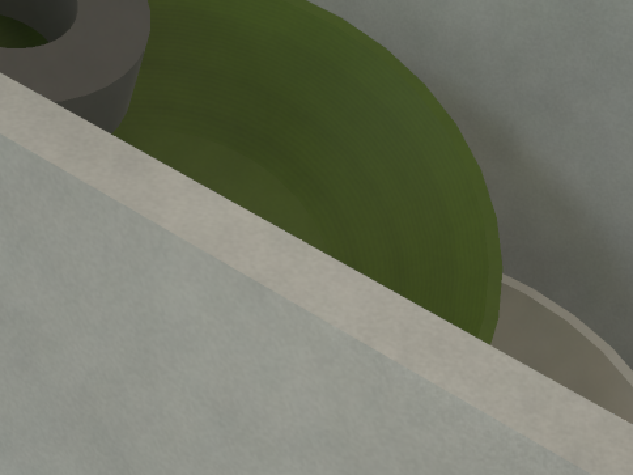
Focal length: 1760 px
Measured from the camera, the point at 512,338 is 42.4 centimetres away.
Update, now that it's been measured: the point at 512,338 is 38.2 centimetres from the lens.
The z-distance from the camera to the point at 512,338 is 38.2 centimetres.
